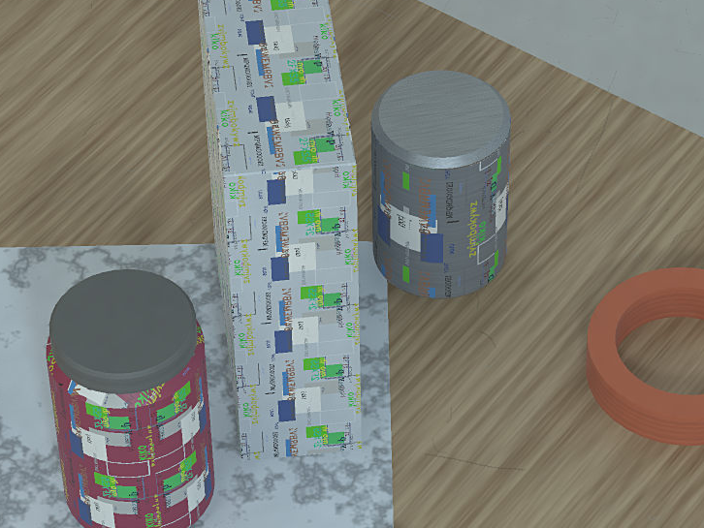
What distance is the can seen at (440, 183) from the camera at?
160 centimeters.
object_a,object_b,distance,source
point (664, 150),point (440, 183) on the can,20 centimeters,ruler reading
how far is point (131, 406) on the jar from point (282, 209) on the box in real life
12 centimeters.
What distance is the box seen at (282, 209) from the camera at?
146 centimeters.
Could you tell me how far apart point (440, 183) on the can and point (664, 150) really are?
20 centimeters.
